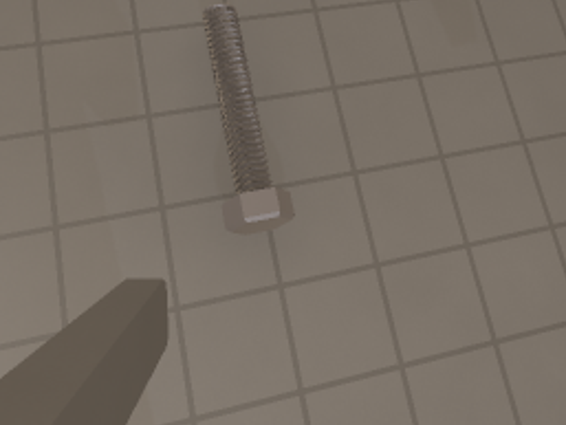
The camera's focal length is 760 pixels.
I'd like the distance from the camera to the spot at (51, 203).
About 20.4 cm
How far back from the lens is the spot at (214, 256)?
About 20.4 cm
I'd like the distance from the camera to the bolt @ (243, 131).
About 20.1 cm
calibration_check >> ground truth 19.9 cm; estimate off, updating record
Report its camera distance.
19.9 cm
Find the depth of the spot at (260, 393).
About 19.5 cm
